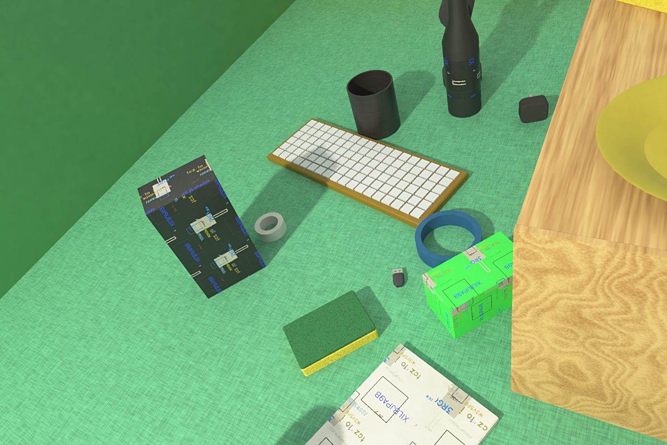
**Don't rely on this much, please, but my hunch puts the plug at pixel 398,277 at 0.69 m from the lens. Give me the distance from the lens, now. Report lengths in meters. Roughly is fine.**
0.7

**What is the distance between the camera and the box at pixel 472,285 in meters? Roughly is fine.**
0.59

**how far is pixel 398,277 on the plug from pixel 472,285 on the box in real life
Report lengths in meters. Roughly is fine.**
0.13

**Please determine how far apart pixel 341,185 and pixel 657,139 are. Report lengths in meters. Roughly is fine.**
0.52

